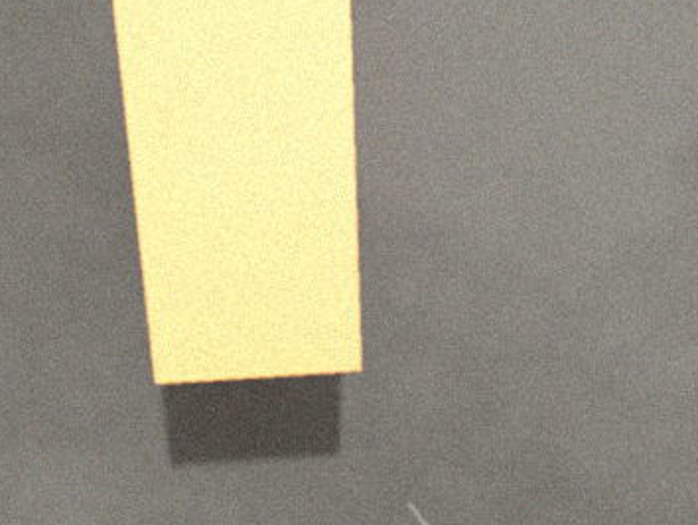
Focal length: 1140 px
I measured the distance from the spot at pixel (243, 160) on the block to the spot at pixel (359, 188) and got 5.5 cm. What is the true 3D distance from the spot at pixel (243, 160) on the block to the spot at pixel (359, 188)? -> 5.5 cm
